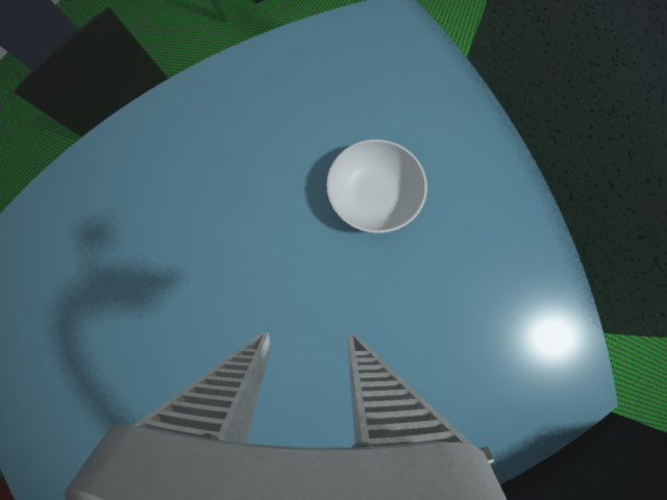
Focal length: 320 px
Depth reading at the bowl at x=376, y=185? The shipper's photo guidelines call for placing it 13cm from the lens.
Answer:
About 42.6cm.
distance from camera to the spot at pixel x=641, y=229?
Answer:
The depth is 42.8cm.
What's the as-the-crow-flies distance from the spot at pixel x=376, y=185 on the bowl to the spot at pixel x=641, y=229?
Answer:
About 56.7cm apart.
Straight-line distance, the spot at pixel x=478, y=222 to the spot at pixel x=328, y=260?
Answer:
My estimate is 21.5cm.
